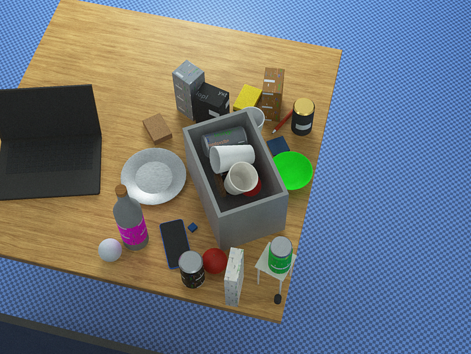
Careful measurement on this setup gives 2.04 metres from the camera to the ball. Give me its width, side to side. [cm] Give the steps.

Distance from the camera = 204.0 cm (from the question)
Opposite edges: (101, 241), (118, 258)
Span in the image = √((118 − 101)² + (258 − 241)²) = 24 px
Focal length ≈ 720 px
True span = distance from the camera × span in the image ÷ focal length = 204.0 × 24 ÷ 720 = 6.8 cm
